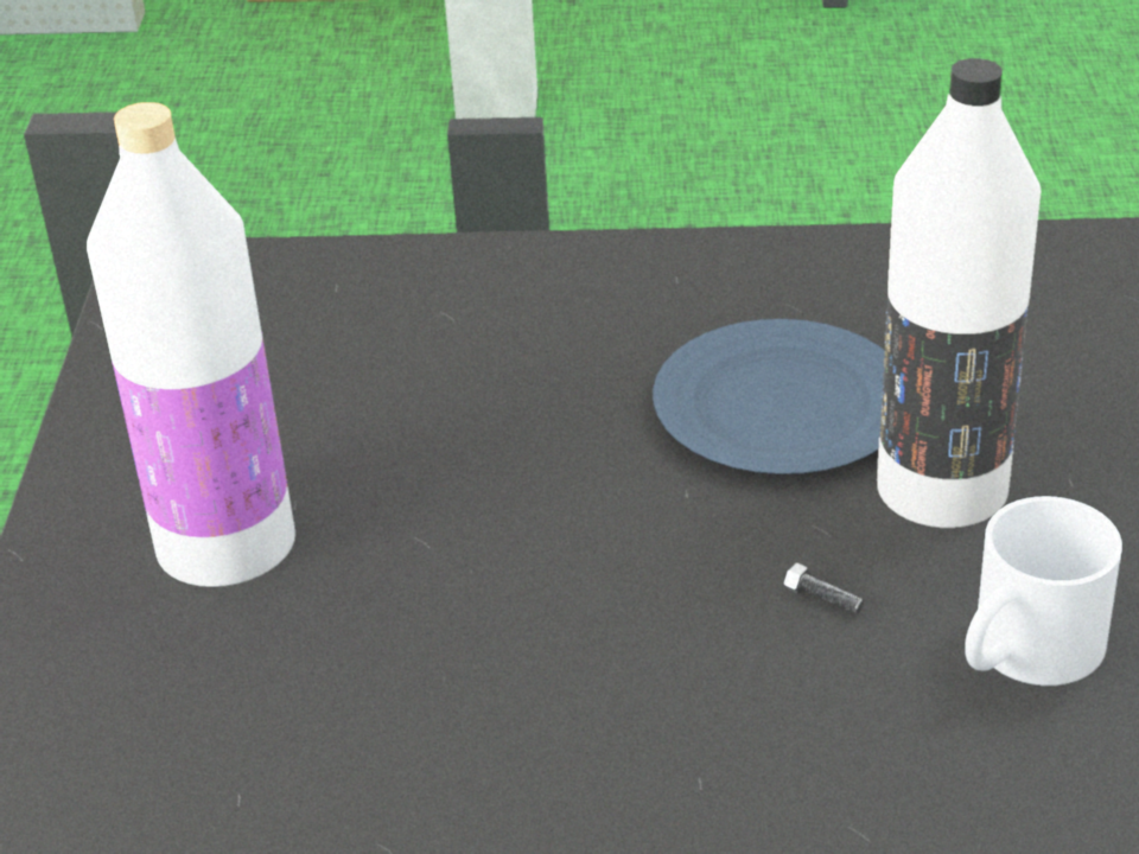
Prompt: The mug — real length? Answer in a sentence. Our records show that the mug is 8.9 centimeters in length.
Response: The overall length of the mug works out to 8.9 centimeters.

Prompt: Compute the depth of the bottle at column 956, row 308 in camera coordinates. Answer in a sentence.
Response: The distance from the camera to the bottle at column 956, row 308 is 97.5 centimeters.

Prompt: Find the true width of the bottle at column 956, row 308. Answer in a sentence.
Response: For the bottle at column 956, row 308, the width is 6.7 centimeters.

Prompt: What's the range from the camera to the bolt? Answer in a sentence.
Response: The bolt sits 100.7 centimeters from the camera.

